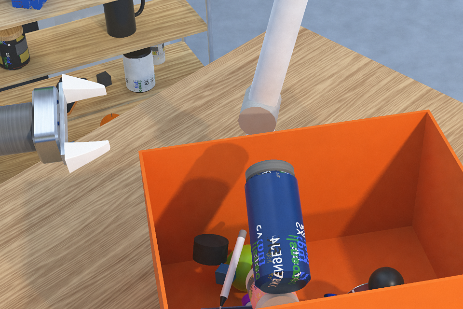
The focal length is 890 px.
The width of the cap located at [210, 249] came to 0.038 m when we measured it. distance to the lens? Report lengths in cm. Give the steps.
Real size ≈ 3.8 cm (given)
Edge pixels: (193, 248), (227, 251)
Apparent size = √((227 − 193)² + (251 − 248)²) = 34 px
Depth = focal length × real size ÷ apparent size = 890 × 3.8 ÷ 34 = 99.5 cm
